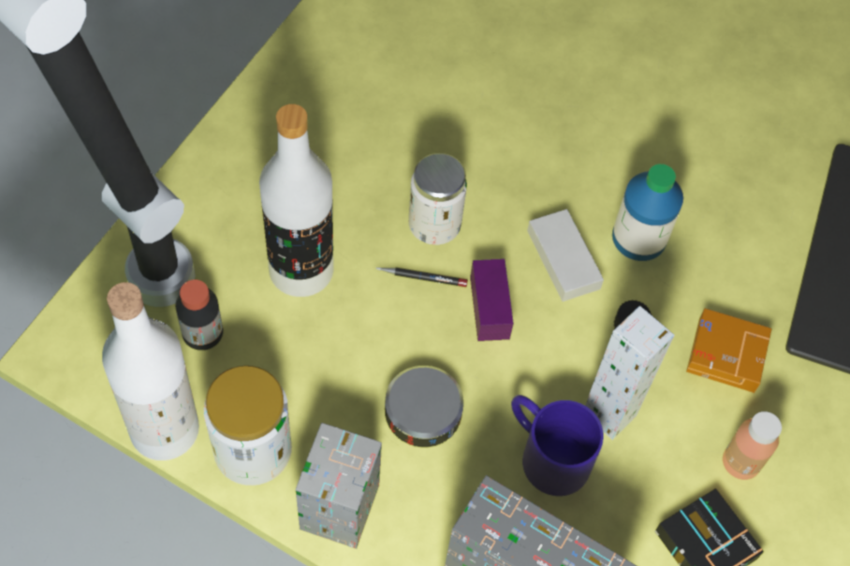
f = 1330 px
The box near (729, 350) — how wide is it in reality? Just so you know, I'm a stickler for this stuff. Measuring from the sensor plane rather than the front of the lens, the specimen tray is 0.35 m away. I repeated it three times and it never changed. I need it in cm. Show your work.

Distance from the camera ≈ 148.1 cm
Opposite edges: (693, 339), (764, 361)
Size in pixels = √((764 - 693)² + (361 - 339)²) = 74 px
Physical size = distance from the camera × size in pixels / focal length = 148.1 × 74 / 1330 = 8.2 cm
